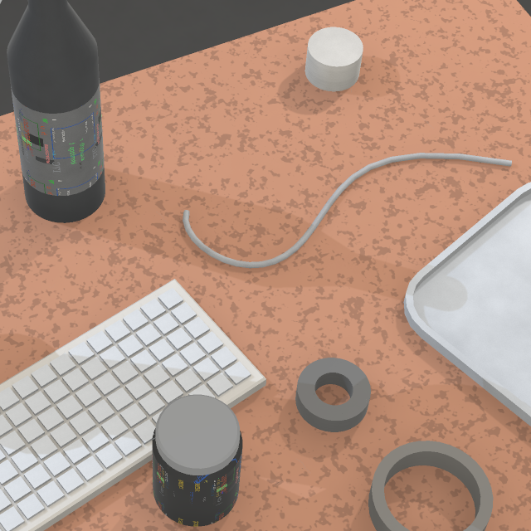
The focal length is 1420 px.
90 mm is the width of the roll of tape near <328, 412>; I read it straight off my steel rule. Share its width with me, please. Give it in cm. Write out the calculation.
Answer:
True size ≈ 9.0 cm (as stated)
So the width is 9.0 cm.
